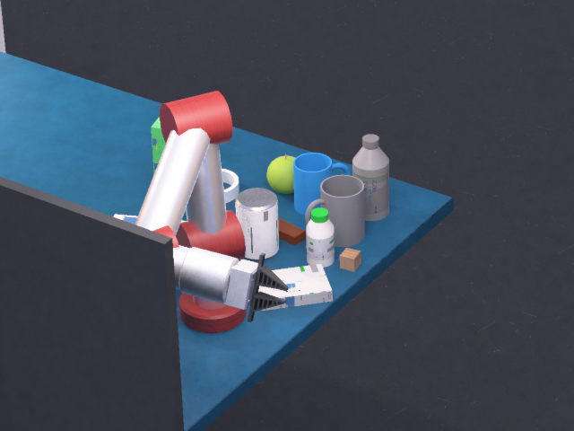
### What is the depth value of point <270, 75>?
6.5 m.

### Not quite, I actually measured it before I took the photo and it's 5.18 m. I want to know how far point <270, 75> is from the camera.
5.18 m.

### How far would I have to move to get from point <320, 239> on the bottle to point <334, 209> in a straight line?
0.06 m.

